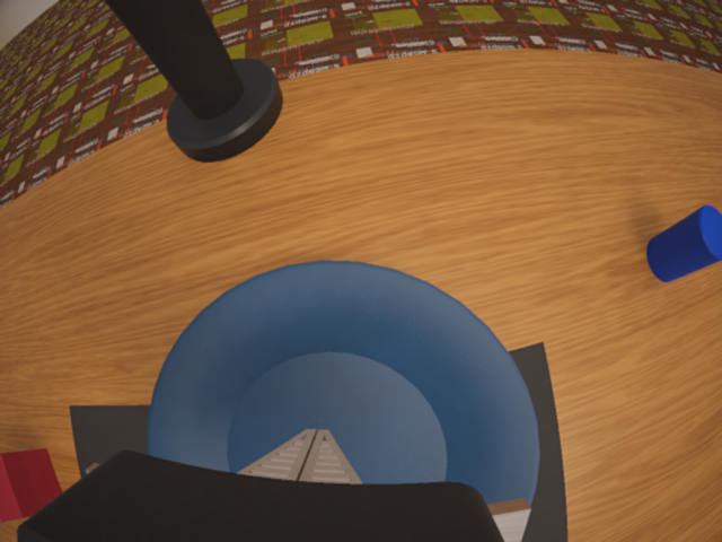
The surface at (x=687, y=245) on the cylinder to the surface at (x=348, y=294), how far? Approximately 19.8 cm
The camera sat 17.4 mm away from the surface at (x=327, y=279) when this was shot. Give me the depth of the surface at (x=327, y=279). 17.4 mm can't be right. It looks like about 17.4 cm.
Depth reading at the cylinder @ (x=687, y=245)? Approximately 13.7 cm
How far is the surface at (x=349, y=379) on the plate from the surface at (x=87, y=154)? Approximately 171.9 cm
